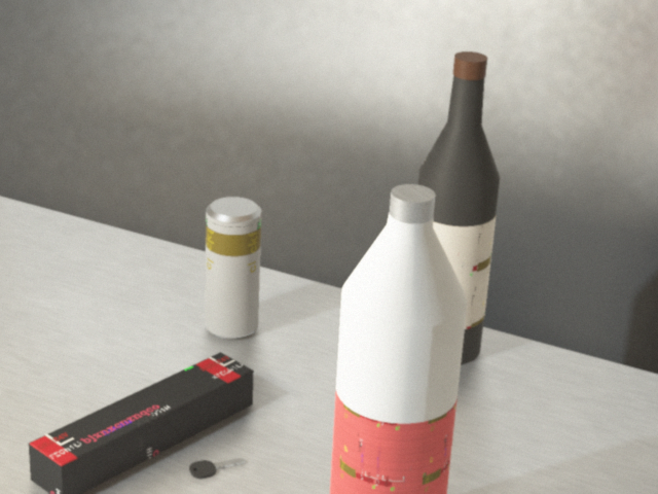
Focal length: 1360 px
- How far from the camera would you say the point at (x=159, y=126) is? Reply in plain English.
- Roughly 179.9 cm from the viewpoint.
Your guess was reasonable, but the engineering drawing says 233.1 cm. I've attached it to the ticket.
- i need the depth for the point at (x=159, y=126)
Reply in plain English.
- Depth: 233.1 cm.
